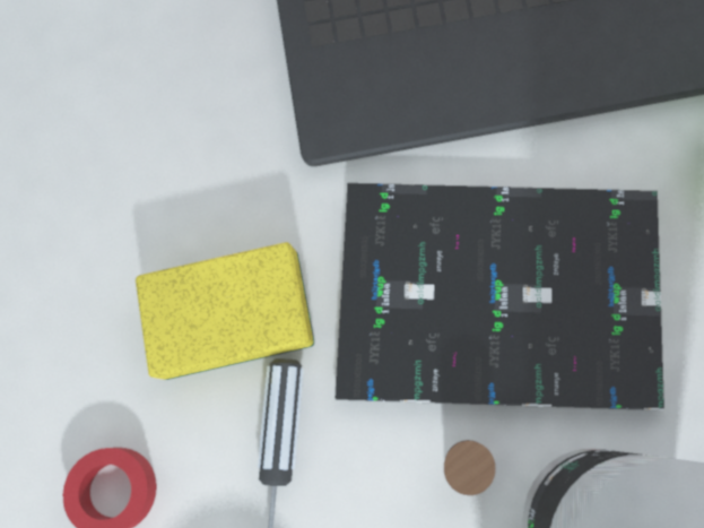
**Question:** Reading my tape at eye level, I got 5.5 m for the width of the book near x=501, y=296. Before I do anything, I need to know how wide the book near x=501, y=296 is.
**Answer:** That 5.5 m doesn't fit this picture. I'd estimate 5.5 inches.

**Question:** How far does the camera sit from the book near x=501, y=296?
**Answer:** 23.2 inches, roughly.

